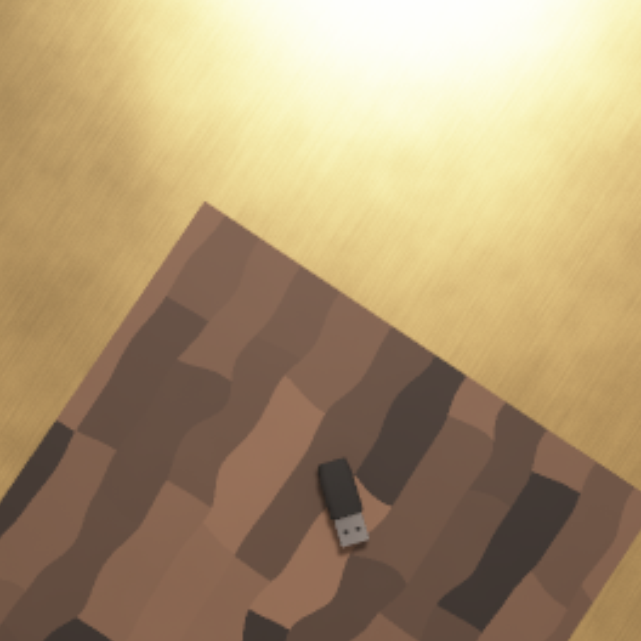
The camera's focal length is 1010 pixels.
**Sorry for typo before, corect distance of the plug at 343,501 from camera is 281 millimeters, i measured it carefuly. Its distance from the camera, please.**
281 millimeters

